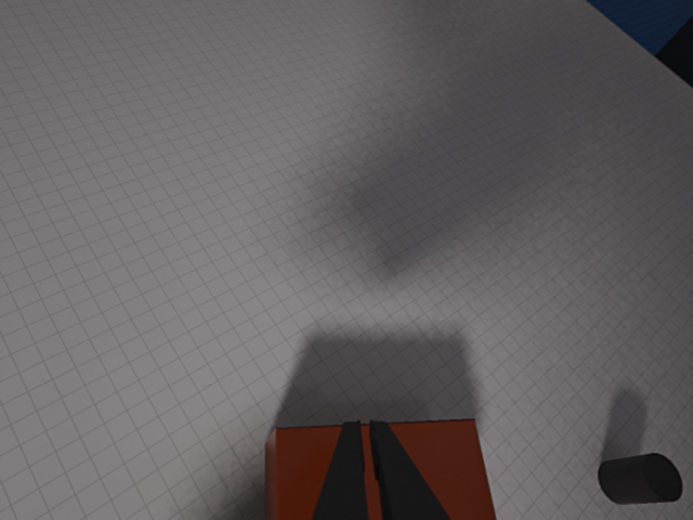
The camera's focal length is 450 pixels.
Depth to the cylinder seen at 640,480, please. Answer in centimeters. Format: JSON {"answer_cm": 19}
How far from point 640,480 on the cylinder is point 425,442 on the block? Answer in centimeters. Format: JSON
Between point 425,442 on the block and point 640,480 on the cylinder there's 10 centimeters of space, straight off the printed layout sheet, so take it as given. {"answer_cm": 10}
